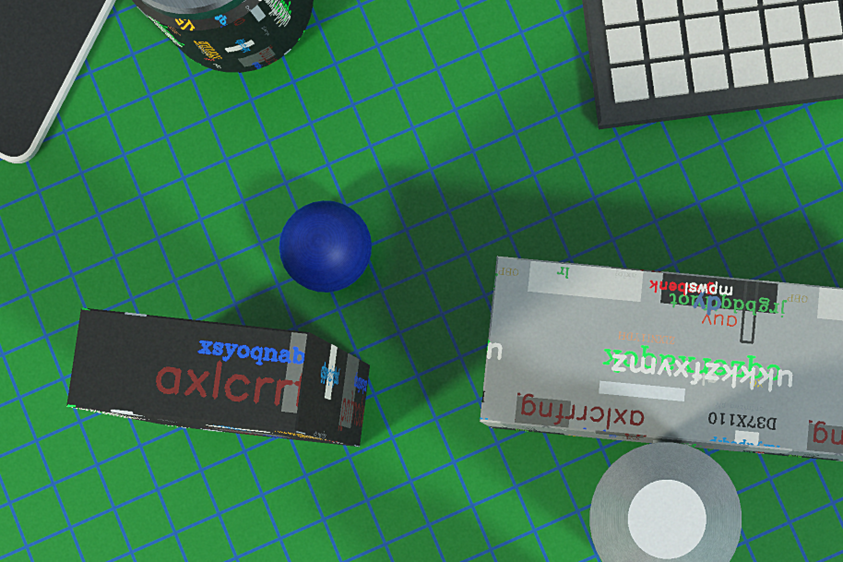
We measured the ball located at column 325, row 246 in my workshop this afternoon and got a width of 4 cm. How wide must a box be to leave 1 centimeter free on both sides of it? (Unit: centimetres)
6 centimeters
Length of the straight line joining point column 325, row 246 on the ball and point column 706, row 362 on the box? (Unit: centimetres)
17.8 centimeters
